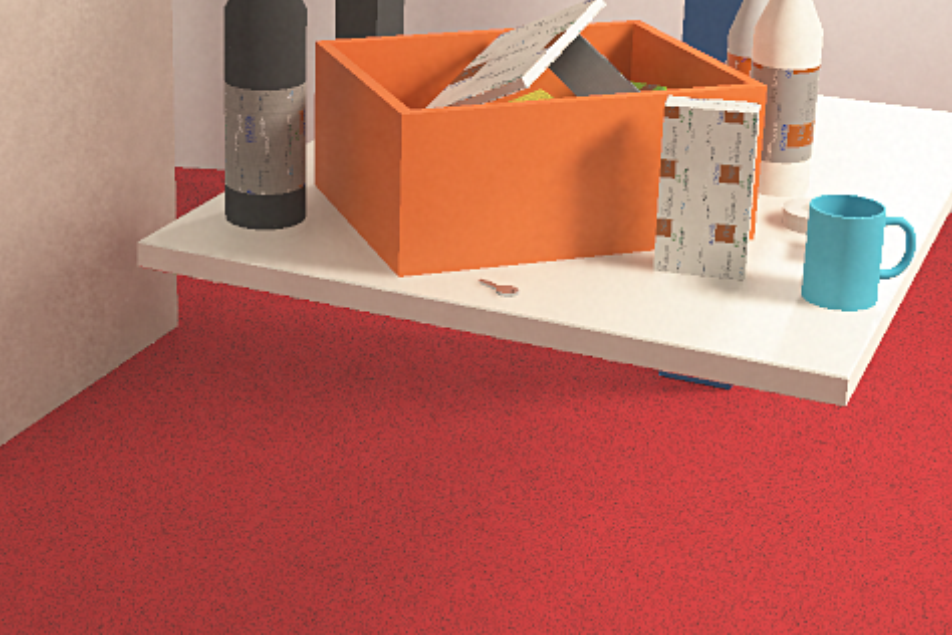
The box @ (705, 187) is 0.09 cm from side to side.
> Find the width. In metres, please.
I think there's been a mix-up: it looks like 0.09 m, not 0.09 cm.
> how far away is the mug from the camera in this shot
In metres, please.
roughly 1.76 m
